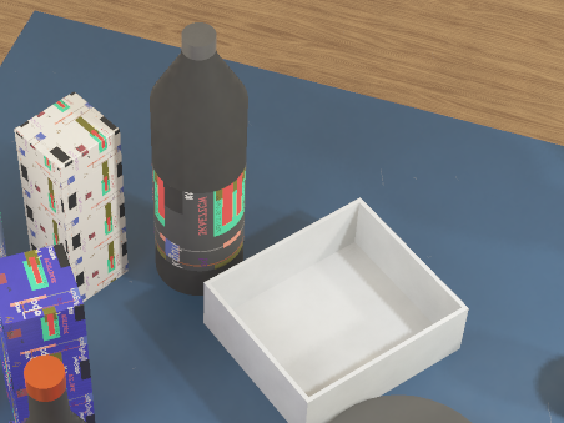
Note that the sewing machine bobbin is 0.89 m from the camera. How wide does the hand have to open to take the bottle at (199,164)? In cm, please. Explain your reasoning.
Distance from the camera ≈ 147.5 cm
Endpoints: (152, 159), (246, 159)
Size in pixels = 246 − 152 = 94 px
Focal length ≈ 1620 px
Actual size = distance from the camera × size in pixels ÷ focal length = 147.5 × 94 ÷ 1620 = 8.6 cm
